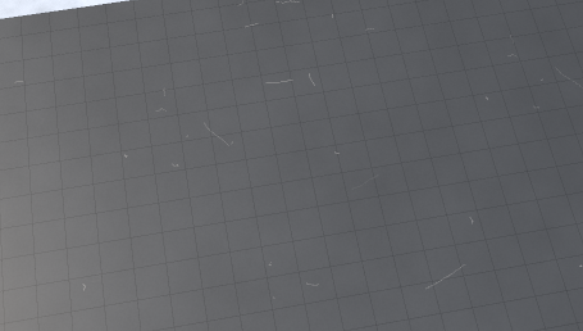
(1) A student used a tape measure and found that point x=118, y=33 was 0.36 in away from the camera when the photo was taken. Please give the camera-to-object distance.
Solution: About 12.1 in, going by the photo. Is 0.36 in a typo?
